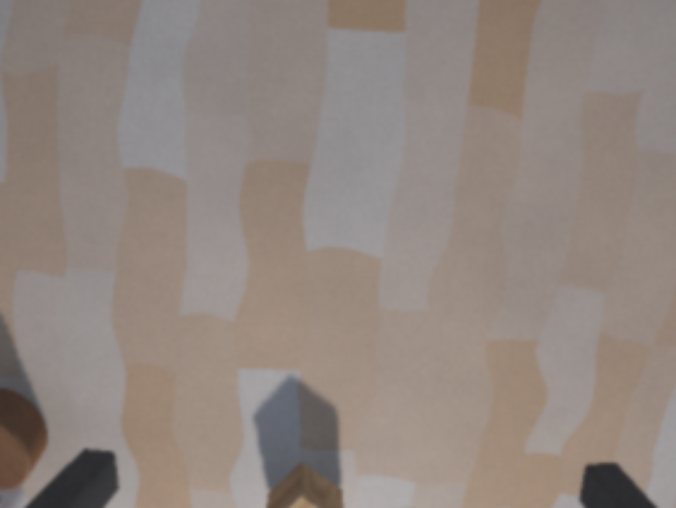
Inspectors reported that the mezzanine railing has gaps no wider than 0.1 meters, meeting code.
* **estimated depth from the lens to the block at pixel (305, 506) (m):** 0.206
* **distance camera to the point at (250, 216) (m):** 0.198
